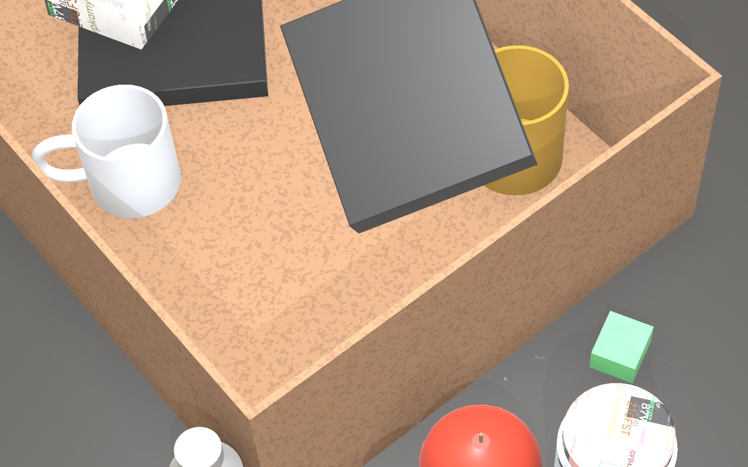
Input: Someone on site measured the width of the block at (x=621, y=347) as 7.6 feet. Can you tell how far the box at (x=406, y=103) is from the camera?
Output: Roughly 4 feet
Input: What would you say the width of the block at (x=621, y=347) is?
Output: 7.6 feet can't be right. It looks like about 0.1 feet.
